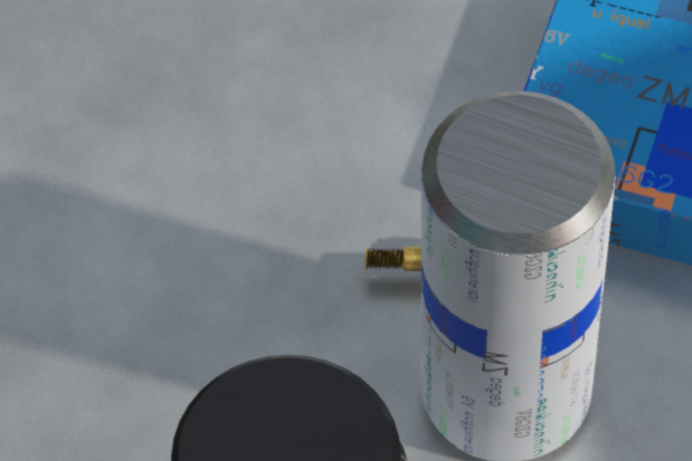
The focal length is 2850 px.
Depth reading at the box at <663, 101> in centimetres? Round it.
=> 92
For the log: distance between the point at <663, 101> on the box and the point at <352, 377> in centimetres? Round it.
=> 21
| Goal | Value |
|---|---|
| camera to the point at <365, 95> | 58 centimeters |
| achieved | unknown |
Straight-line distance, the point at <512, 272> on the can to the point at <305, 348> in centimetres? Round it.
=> 14
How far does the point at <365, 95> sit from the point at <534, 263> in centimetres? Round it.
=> 19
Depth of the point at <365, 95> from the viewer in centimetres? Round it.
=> 95
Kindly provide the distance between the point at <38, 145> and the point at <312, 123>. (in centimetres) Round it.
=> 9
